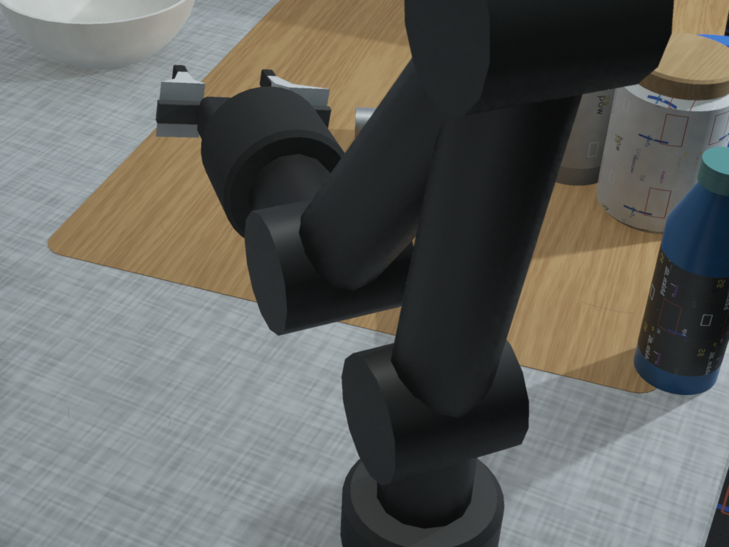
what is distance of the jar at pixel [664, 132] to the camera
31 inches
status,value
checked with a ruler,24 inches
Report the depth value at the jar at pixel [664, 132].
24 inches
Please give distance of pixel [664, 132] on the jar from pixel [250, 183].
10 inches
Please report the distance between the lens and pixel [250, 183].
19 inches
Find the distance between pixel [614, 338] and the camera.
23 inches
